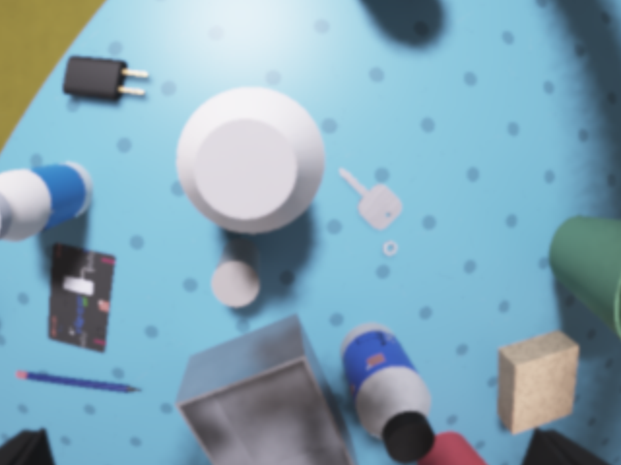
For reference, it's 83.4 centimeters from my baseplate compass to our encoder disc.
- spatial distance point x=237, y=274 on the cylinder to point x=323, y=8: 19.6 centimeters
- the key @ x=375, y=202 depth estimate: 32.4 centimeters
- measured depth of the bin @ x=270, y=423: 35.4 centimeters
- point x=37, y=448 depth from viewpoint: 7 centimeters
